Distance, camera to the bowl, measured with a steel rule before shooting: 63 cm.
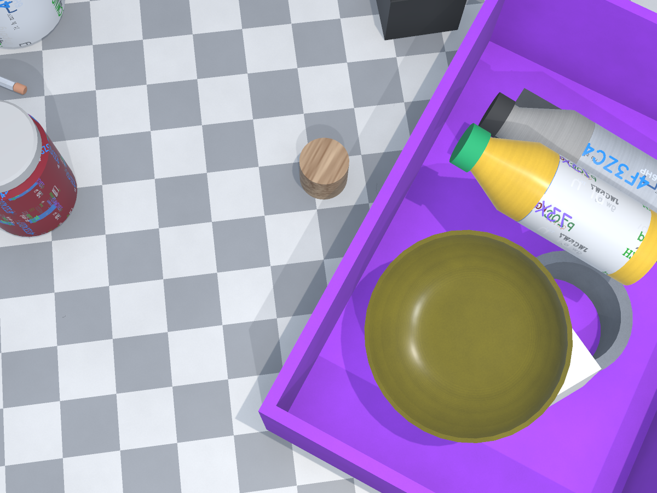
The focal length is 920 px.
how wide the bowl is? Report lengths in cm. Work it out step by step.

Distance ~ 63.0 cm (your figure)
Endpoints: (364, 336), (572, 336)
Apparent size = 572 - 364 = 208 px
True size = distance * apparent size / focal length = 63.0 * 208 / 920 = 14.2 cm
